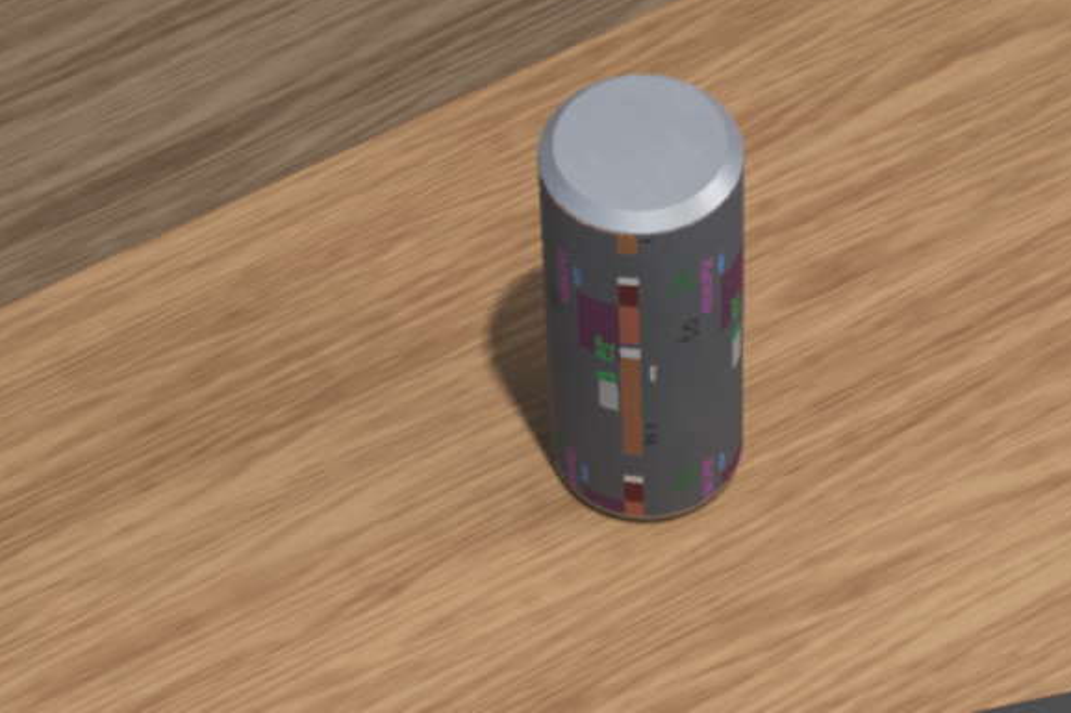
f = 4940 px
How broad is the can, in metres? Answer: 0.05
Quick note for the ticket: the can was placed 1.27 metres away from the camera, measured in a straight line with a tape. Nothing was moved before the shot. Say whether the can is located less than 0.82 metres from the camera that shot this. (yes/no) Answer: No.
